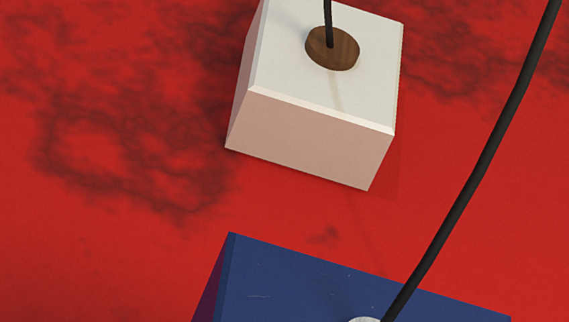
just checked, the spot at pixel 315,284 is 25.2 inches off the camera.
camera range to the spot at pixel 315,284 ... 25.2 inches
